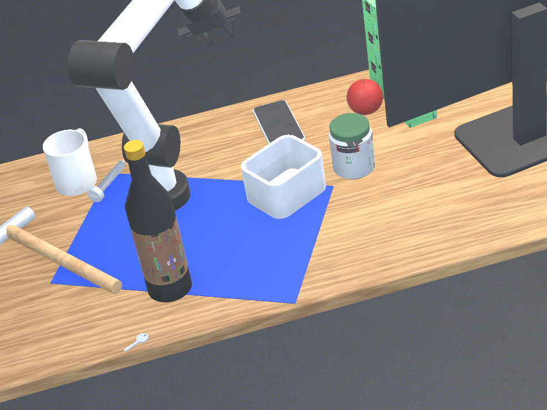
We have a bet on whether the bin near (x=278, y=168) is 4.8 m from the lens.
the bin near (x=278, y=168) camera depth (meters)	2.3
